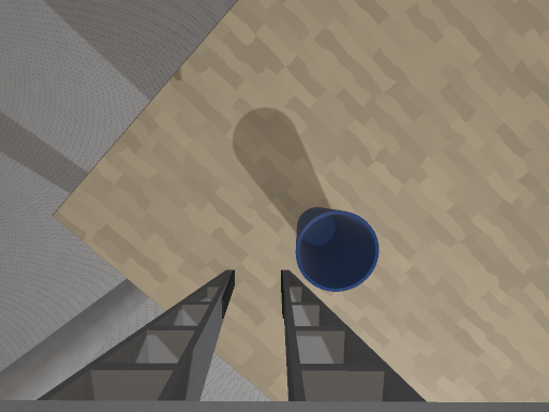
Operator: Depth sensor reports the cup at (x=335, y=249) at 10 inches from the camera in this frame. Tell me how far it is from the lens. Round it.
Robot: 10 inches.
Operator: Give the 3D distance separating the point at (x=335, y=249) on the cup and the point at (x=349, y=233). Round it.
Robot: Roughly 1 inch.
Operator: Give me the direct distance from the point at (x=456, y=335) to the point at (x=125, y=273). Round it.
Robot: Roughly 14 inches.
